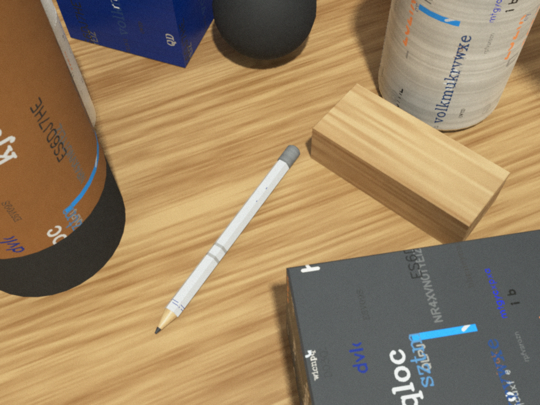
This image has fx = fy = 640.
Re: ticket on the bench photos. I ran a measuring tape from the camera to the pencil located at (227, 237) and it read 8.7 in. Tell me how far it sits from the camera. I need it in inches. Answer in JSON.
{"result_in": 8.7}

